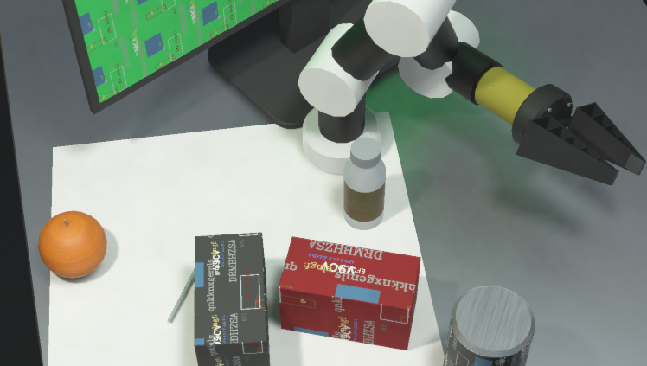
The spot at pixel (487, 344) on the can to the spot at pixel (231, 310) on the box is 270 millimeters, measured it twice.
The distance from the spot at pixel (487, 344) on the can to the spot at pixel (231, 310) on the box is 270 millimeters.
